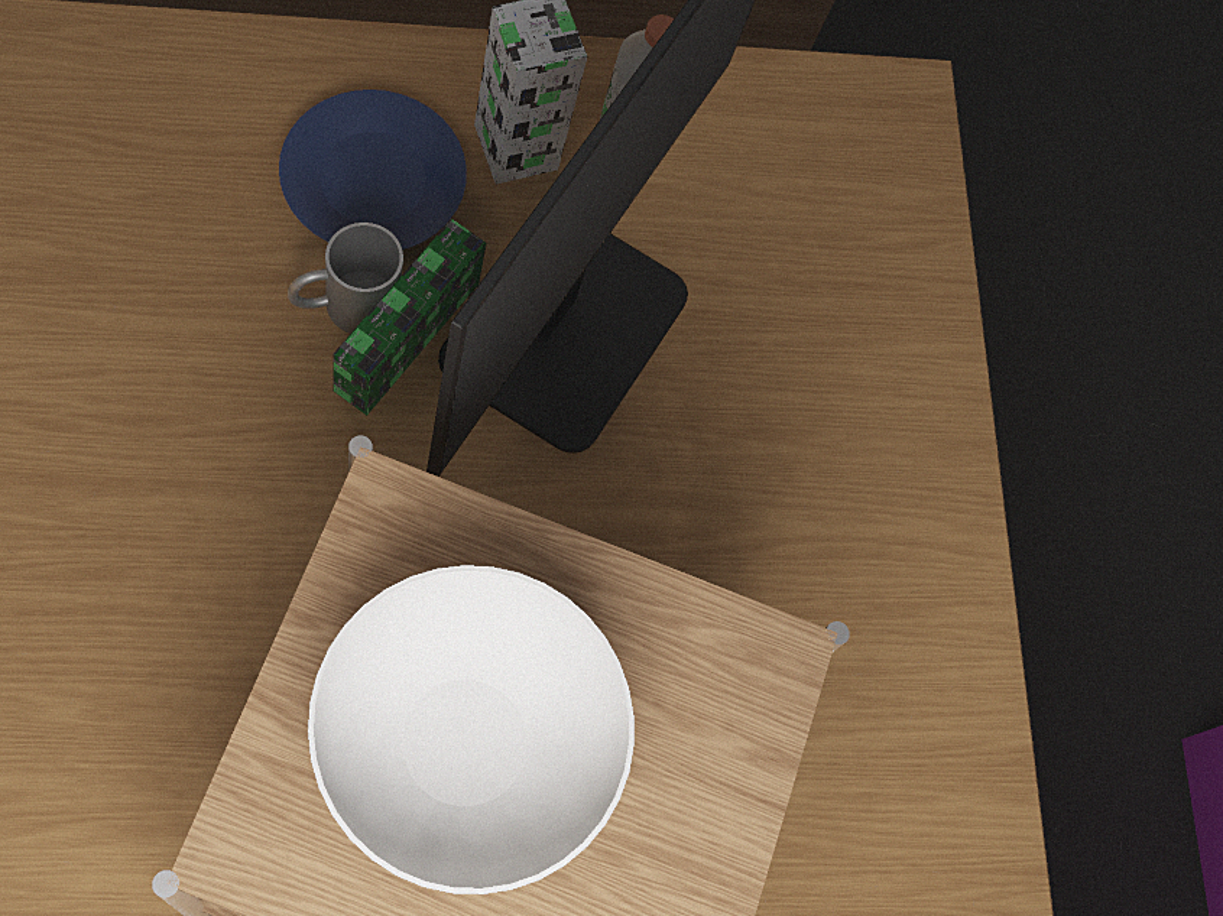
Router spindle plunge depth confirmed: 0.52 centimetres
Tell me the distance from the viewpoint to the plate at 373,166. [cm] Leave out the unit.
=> 154.9
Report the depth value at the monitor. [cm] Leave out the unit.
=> 117.8
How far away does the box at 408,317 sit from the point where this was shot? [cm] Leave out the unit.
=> 140.1
